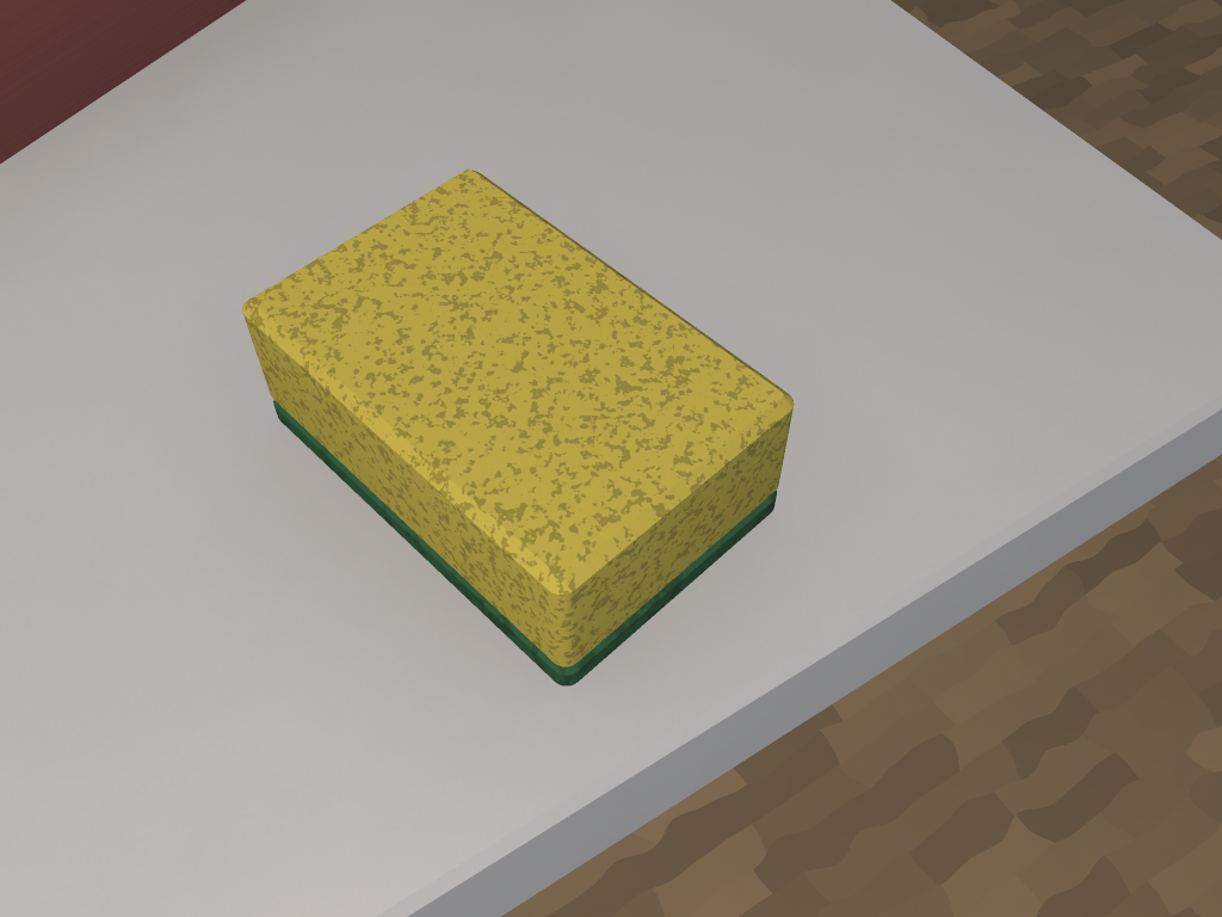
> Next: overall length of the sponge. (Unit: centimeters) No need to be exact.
Approximately 9 cm
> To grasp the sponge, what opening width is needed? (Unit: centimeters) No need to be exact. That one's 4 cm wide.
4 cm
